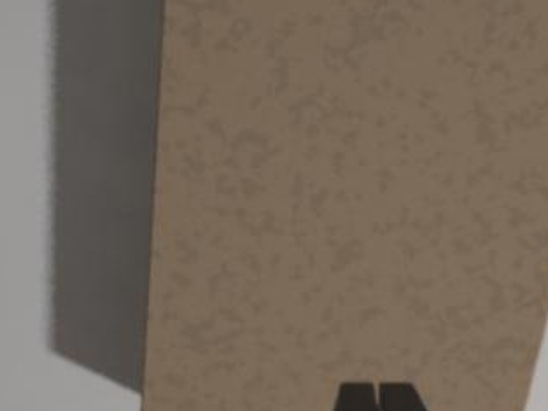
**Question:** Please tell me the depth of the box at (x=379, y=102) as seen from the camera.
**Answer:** It's 231 mm away.

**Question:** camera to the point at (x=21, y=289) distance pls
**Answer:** The camera is 291 mm from the point at (x=21, y=289).

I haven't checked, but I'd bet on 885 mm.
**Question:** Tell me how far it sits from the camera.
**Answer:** Its depth is about 291 mm.

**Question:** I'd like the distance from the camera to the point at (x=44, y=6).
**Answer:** 255 mm or so.

